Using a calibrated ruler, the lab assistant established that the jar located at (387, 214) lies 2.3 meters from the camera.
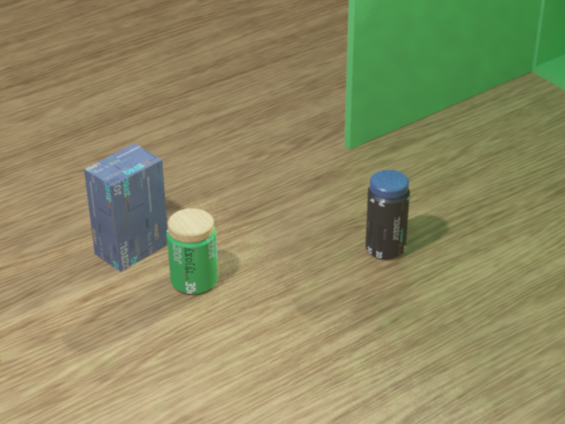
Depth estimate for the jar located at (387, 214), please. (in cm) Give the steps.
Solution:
Distance = 230.0 cm (from the question)
So the depth is 230.0 cm.
